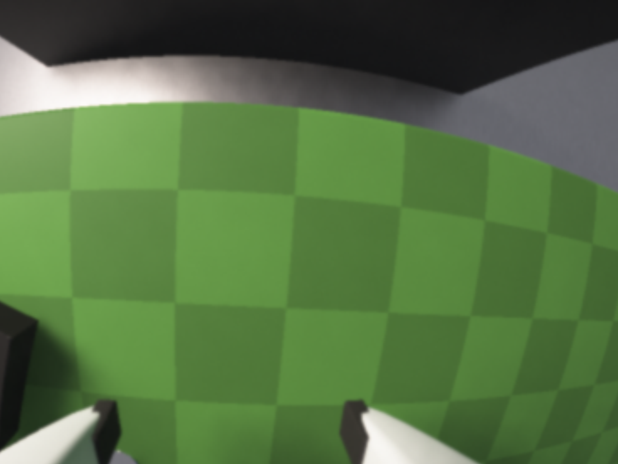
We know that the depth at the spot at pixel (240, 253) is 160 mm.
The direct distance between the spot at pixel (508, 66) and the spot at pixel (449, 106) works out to 279 mm.
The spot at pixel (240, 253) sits 160 mm from the camera.
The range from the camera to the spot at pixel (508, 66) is 752 mm.
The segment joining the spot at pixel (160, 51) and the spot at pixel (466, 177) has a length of 887 mm.
